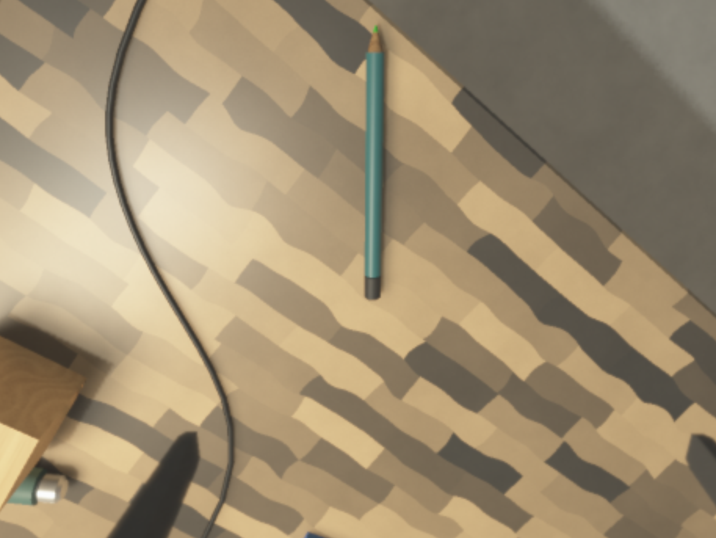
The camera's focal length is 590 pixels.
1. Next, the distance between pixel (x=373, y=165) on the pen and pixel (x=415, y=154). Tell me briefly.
Straight-line distance, pixel (x=373, y=165) on the pen to pixel (x=415, y=154): 2.5cm.
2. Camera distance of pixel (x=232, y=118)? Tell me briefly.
Seen from the camera, pixel (x=232, y=118) lies at a depth of 30.3cm.
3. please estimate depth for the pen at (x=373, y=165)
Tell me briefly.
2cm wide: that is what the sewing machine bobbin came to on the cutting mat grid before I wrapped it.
The depth of the pen at (x=373, y=165) is 30.3cm.
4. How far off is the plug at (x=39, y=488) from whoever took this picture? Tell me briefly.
Seen from the camera, the plug at (x=39, y=488) lies at a depth of 35.5cm.
